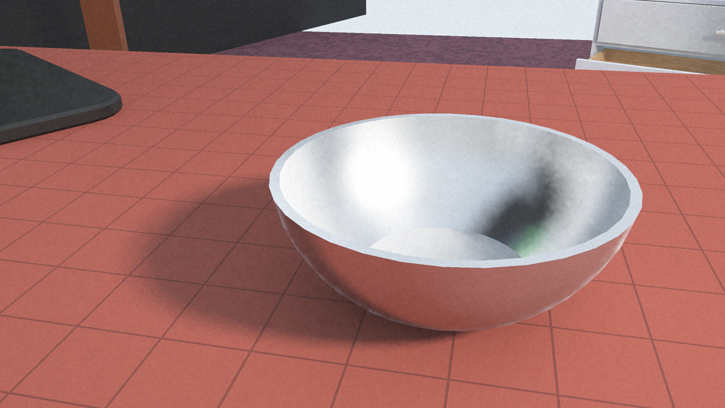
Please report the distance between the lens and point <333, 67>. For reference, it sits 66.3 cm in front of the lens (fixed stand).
Depth: 66.3 cm.
